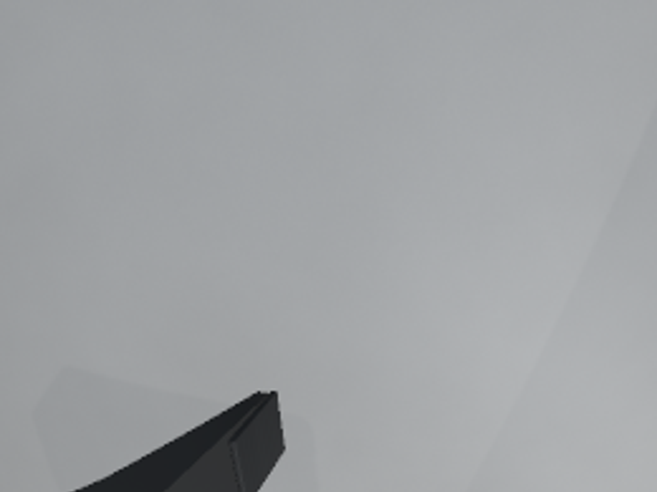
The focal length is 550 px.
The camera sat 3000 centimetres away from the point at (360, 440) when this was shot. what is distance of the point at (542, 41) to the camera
9.8 centimetres
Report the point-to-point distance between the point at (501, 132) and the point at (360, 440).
8.4 centimetres
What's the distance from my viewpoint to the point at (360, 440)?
Roughly 13.6 centimetres. The 3000 centimetres figure must have the wrong number or unit.
